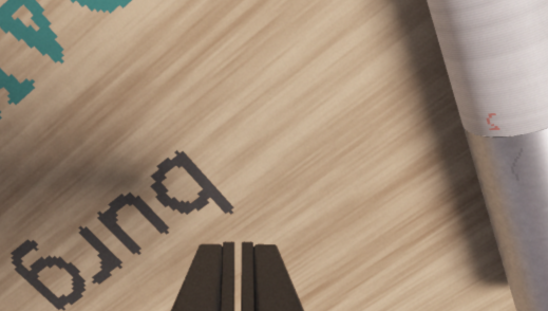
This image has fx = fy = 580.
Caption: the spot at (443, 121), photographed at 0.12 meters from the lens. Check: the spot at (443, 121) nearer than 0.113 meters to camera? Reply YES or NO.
NO.
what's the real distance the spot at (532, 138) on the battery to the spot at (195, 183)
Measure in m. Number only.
0.066
